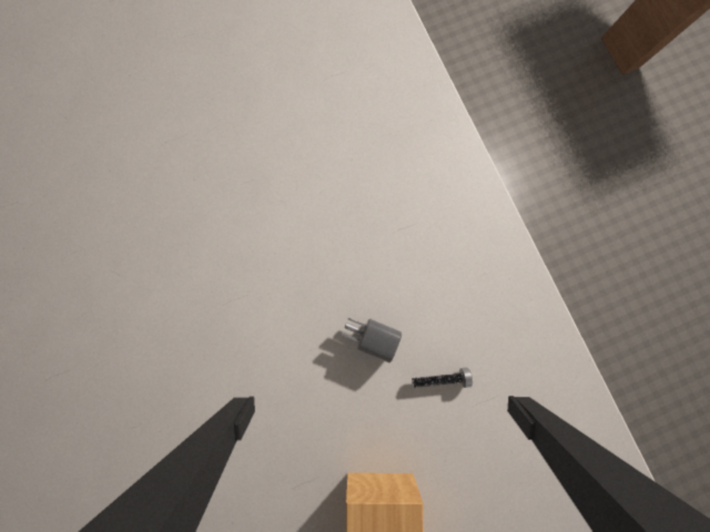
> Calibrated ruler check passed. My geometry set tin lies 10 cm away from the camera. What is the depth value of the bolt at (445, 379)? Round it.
The range from the camera to the bolt at (445, 379) is 26 cm.
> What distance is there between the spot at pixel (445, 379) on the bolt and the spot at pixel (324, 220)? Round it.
The vector from the spot at pixel (445, 379) on the bolt to the spot at pixel (324, 220) has a length of 16 cm.
